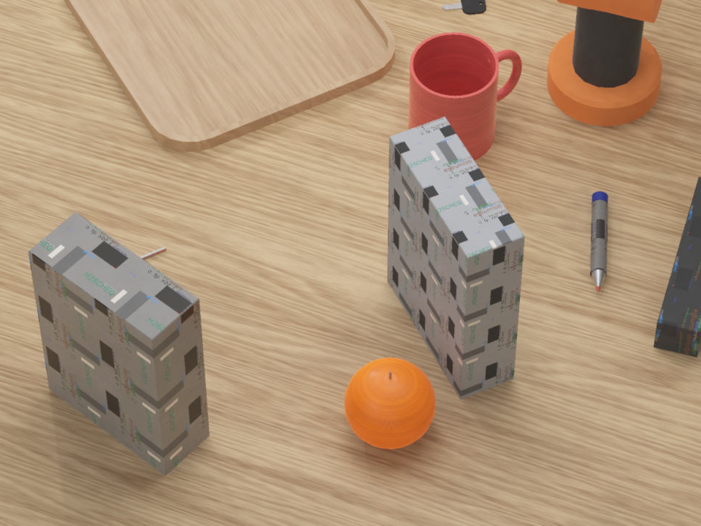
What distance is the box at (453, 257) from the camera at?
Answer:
approx. 2.38 metres
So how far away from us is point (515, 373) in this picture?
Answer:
approx. 2.53 metres
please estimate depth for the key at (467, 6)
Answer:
approx. 2.82 metres
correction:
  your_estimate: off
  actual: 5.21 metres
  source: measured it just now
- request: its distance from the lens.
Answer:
5.21 metres
